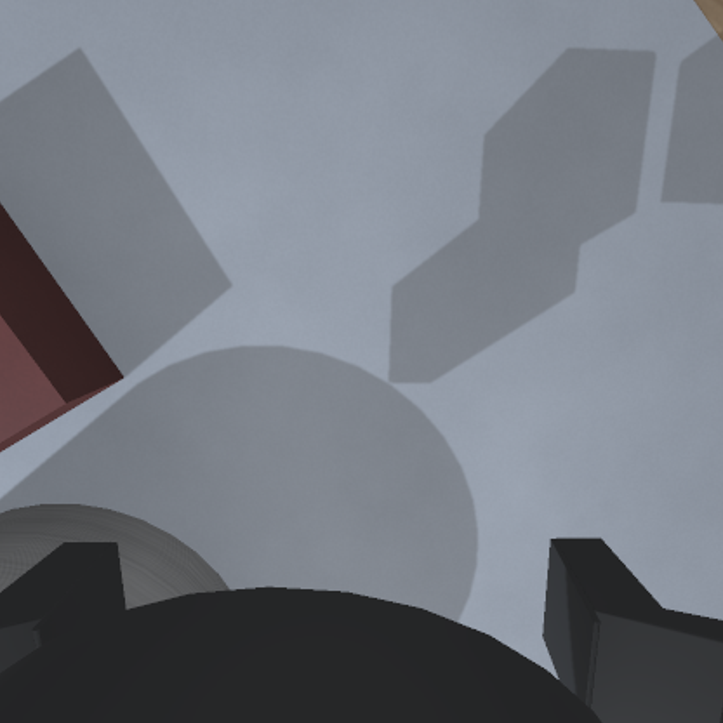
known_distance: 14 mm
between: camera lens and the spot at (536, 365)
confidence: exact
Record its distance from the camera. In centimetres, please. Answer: 14 mm can't be right. It looks like about 13.7 centimeters.
